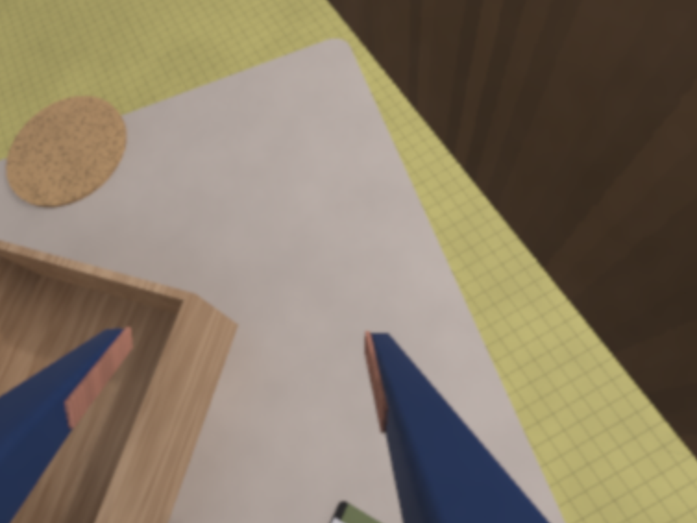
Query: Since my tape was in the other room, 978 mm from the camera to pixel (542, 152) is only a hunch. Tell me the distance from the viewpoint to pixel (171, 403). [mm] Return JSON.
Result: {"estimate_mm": 231}
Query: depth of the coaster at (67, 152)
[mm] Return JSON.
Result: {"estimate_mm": 351}
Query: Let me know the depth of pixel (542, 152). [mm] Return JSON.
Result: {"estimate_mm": 881}
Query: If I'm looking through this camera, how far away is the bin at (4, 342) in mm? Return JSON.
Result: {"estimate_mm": 300}
